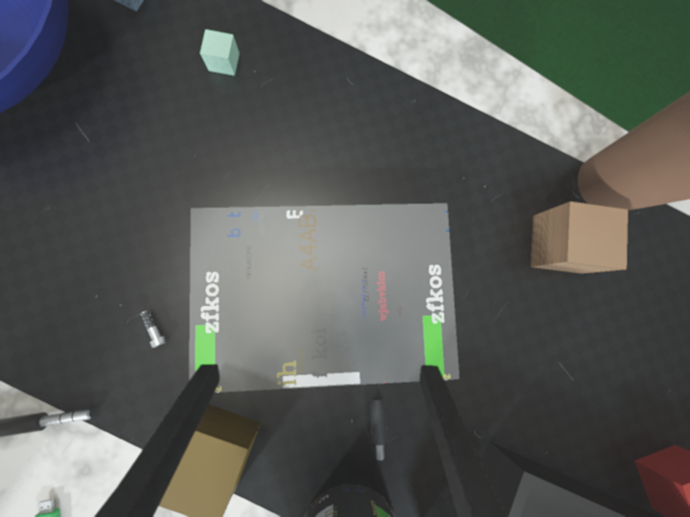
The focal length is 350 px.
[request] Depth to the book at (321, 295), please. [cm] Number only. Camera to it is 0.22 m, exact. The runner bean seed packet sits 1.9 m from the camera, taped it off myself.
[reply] 22
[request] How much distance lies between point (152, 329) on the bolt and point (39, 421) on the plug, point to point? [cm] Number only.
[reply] 8.3
